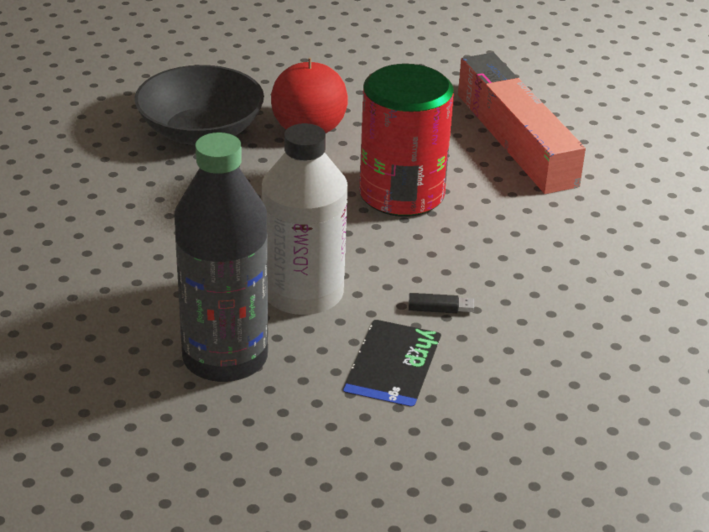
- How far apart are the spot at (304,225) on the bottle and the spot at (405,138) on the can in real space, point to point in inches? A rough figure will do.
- approx. 6 in
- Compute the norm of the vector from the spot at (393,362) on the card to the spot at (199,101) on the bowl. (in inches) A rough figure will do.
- approx. 16 in
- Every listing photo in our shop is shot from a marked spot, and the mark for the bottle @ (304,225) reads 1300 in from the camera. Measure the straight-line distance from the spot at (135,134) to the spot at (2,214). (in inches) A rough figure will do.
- approx. 6 in
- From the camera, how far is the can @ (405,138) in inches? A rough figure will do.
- approx. 45 in
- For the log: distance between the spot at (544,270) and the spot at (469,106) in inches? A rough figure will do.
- approx. 10 in
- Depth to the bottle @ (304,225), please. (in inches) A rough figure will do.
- About 41 in, going by the photo. Is 1300 in a typo?
